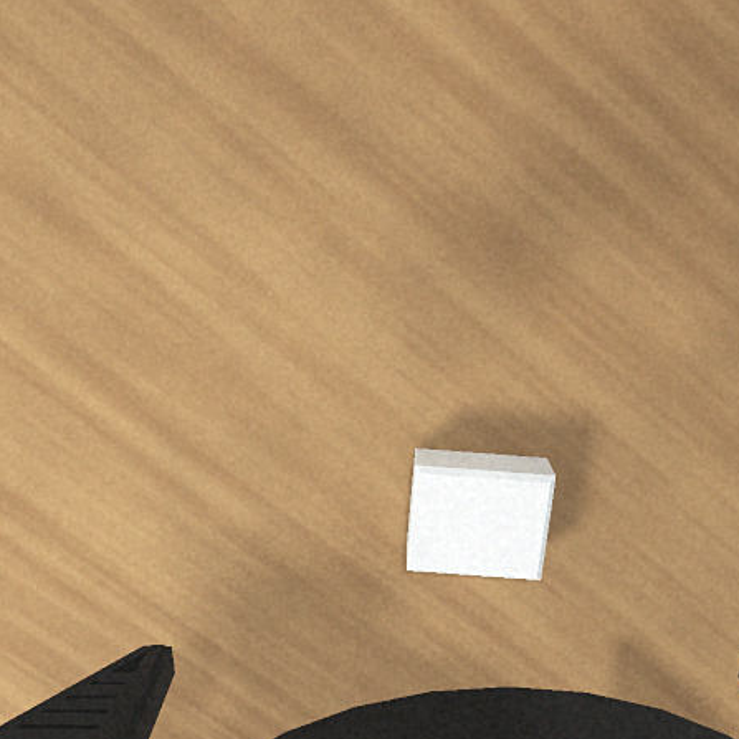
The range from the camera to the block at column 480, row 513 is 176 millimetres.
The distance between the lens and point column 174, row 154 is 174 millimetres.
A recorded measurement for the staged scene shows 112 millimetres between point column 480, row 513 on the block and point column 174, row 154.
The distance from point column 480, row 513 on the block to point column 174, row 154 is 112 millimetres.
